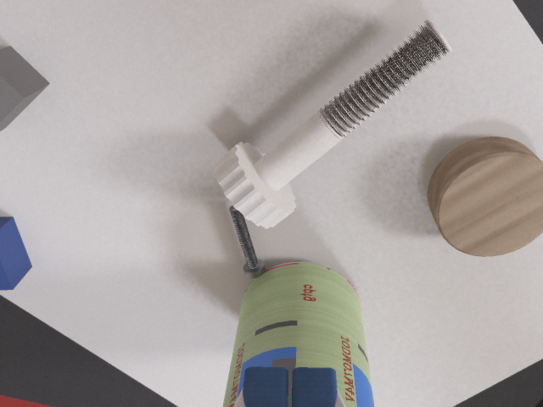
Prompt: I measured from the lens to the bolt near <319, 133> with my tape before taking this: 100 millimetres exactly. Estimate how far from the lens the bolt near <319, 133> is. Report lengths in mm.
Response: 100 millimetres.

